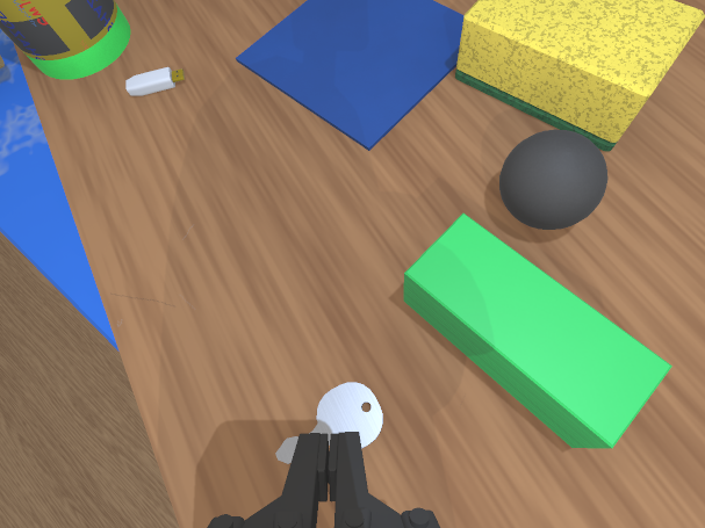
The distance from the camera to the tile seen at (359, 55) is 253 mm.
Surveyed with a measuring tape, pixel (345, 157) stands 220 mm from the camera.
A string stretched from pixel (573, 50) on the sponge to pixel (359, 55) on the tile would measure 112 mm.
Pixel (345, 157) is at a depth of 220 mm.
